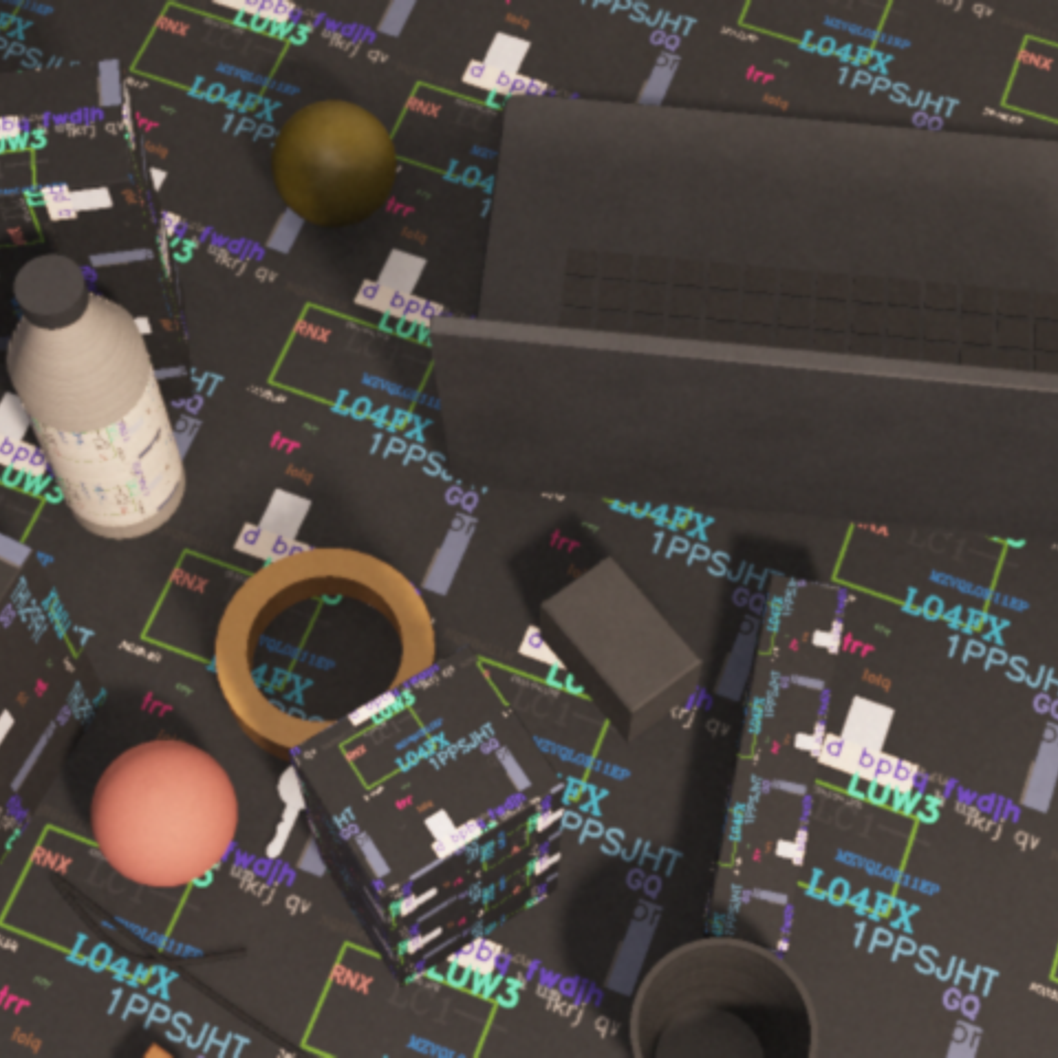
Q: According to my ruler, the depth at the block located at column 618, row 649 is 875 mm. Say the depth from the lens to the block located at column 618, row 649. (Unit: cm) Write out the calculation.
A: Depth ≈ 87.5 cm (your figure)
So the depth is 87.5 cm.
